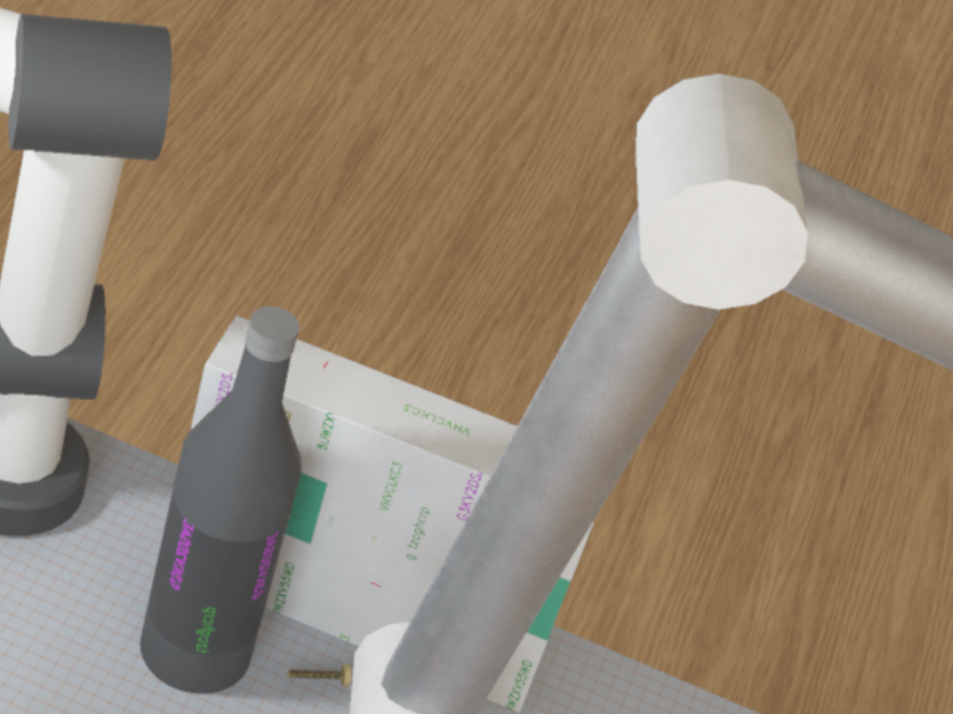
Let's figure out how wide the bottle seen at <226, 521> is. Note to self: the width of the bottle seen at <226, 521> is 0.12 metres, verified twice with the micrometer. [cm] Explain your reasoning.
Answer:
Physical size: about 12.0 cm, as given
So the width is 12.0 cm.
